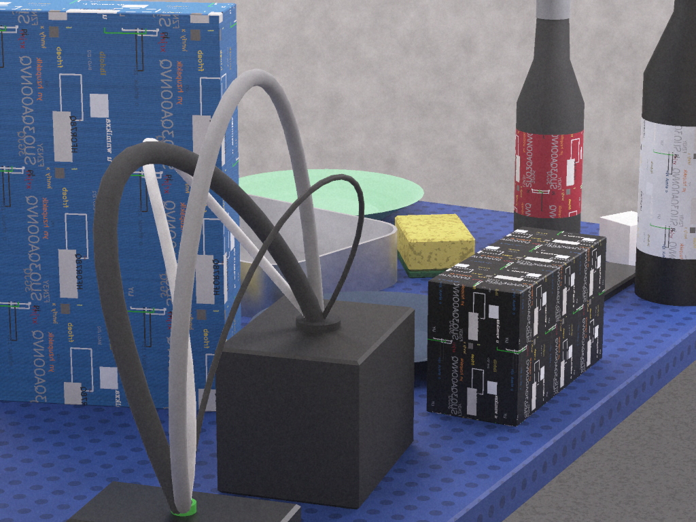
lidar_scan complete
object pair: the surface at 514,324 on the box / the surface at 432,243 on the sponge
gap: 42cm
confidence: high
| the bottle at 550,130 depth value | 188.3cm |
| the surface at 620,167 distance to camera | 523.8cm |
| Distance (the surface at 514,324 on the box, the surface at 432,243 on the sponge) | 42cm |
